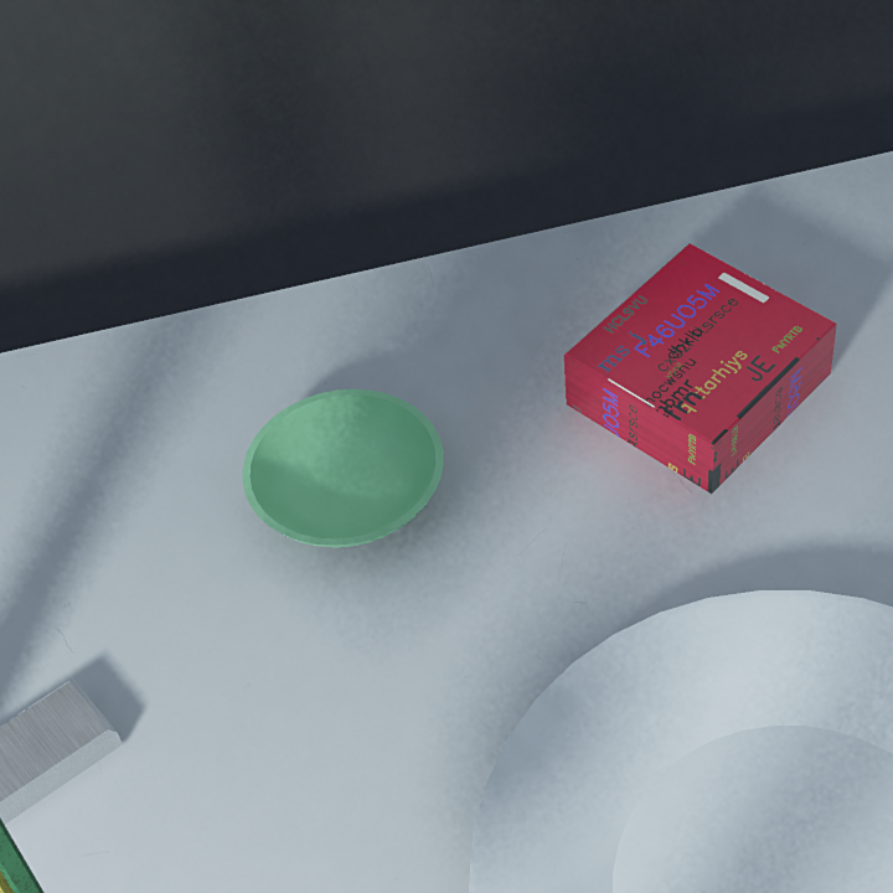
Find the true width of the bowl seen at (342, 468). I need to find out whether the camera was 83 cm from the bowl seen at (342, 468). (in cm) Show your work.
Depth ≈ 67.8 cm
Endpoints: (243, 468), (442, 468)
Size in pixels = 442 − 243 = 199 px
Focal length ≈ 1760 px
Physical size = depth × size in pixels / focal length = 67.8 × 199 / 1760 = 7.7 cm
